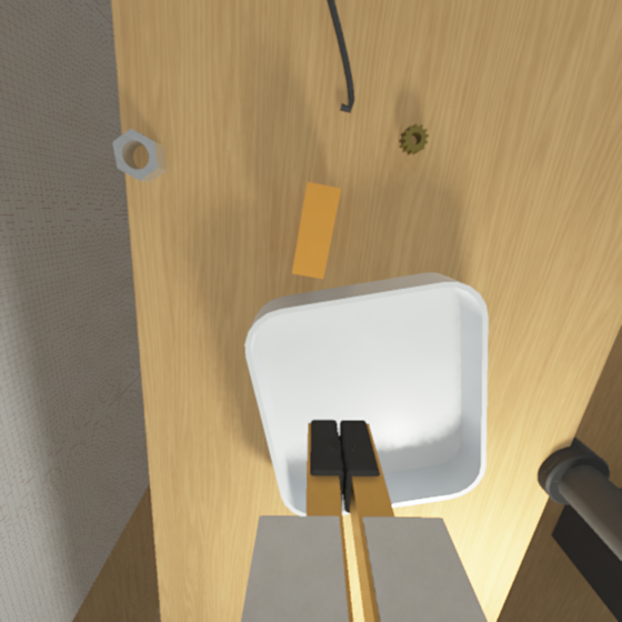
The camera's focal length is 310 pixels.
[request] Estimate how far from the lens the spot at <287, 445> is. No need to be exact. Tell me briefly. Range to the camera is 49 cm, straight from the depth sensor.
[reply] 49 cm, going by the figure you gave.
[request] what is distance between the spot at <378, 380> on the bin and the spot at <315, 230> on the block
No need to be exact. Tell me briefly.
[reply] It comes to 25 cm.
